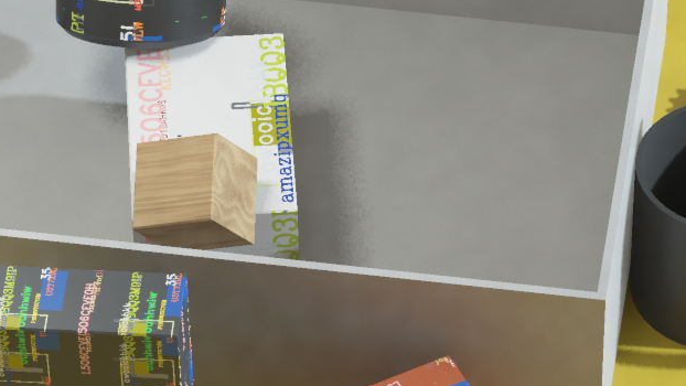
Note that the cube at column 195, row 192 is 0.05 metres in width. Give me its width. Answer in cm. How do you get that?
Real span = 5.0 cm (your figure)
So the width is 5.0 cm.
